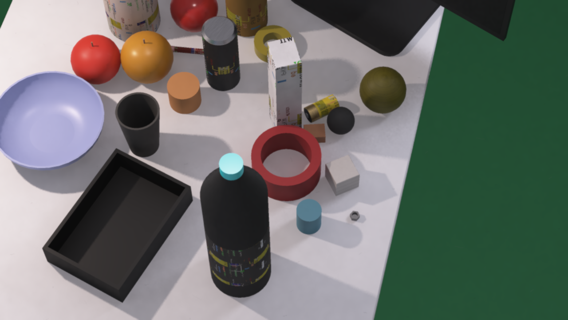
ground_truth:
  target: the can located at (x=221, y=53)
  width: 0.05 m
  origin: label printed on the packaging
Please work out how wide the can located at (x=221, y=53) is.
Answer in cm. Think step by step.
Physical size = 5.0 cm (as stated)
No estimate is needed, so the answer is 5.0 cm.
